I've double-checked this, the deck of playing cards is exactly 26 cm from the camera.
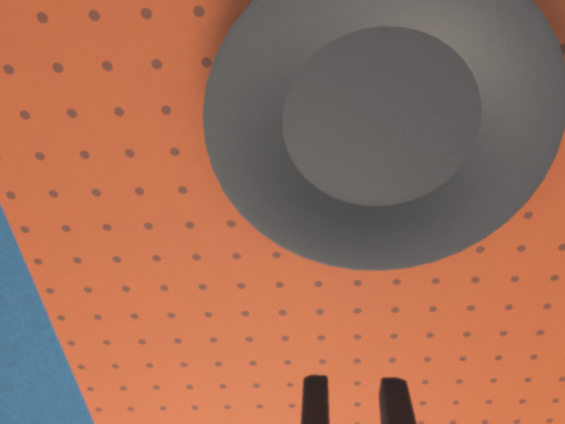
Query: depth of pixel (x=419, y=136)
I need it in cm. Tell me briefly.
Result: Somewhere near 32.5 centimeters.
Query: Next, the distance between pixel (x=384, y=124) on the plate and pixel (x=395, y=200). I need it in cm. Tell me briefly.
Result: Roughly 5.2 centimeters in a straight line.
